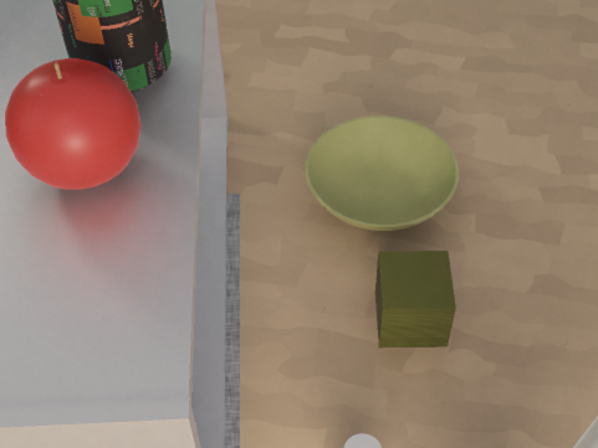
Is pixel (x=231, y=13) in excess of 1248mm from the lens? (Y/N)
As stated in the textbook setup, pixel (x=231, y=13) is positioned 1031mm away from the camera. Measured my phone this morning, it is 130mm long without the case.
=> N.
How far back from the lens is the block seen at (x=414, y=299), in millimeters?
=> 695mm.
